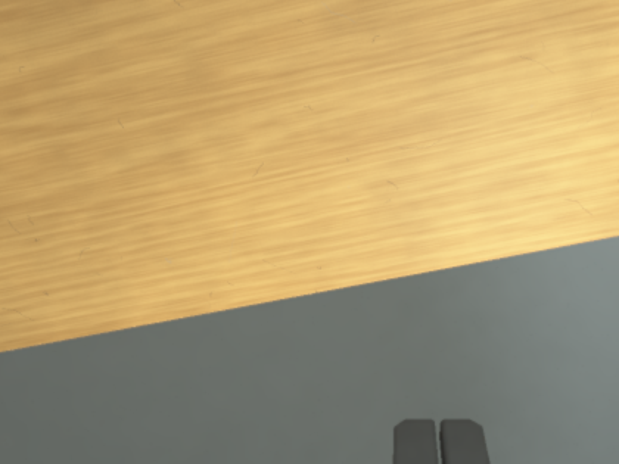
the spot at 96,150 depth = 43 cm
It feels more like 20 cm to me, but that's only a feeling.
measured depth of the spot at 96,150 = 43 cm
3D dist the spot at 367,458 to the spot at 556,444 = 51 cm
